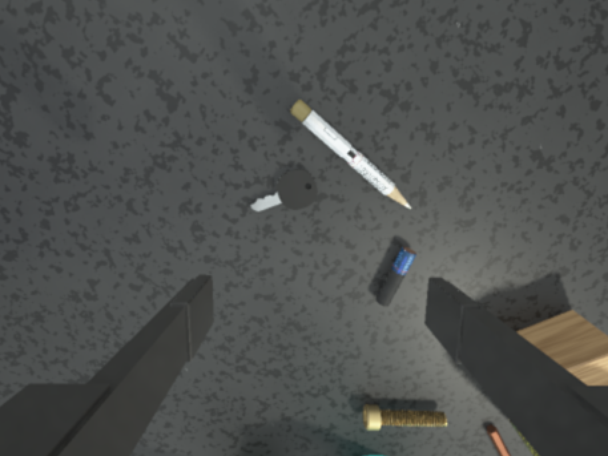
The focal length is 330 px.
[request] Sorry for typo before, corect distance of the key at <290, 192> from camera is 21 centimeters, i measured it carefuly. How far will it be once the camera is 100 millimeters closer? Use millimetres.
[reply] 110 millimeters
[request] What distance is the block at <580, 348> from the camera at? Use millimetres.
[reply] 229 millimeters
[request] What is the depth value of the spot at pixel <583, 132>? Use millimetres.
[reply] 208 millimeters
